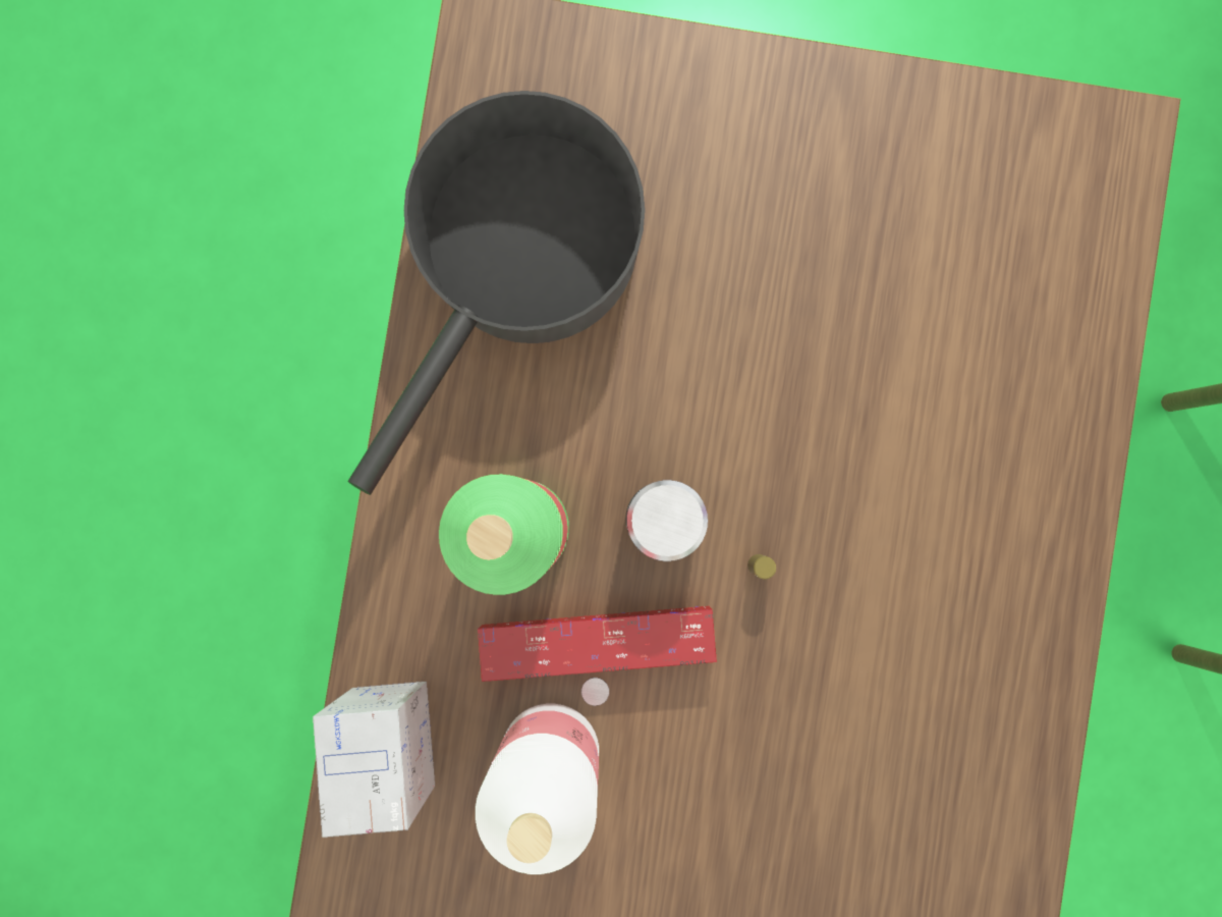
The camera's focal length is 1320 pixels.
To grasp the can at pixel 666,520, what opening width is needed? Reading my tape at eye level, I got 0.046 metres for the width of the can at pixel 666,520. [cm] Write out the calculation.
Physical size = 4.6 cm (given)
There's nothing to calculate: the width is 4.6 cm.
